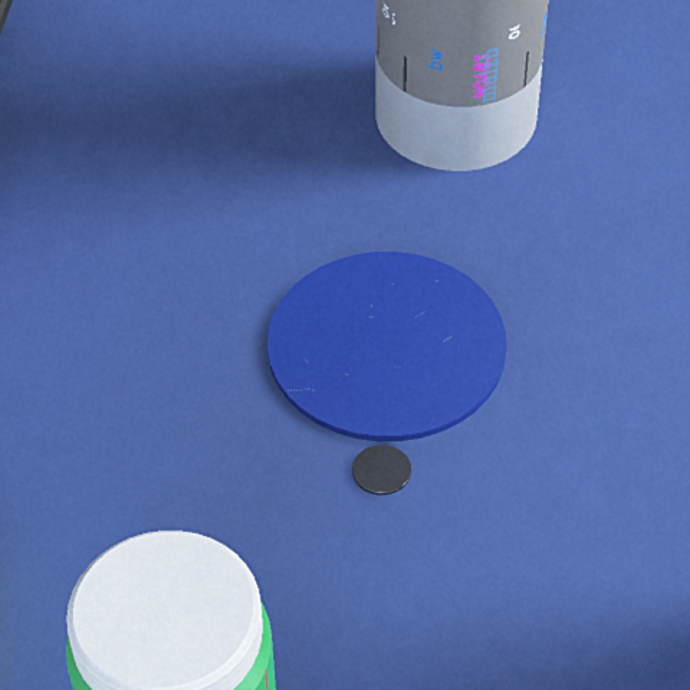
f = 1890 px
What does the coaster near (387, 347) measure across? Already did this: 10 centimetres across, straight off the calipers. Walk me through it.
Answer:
Actual size = 10.0 cm (your figure)
There's nothing to calculate: the width is 10.0 cm.
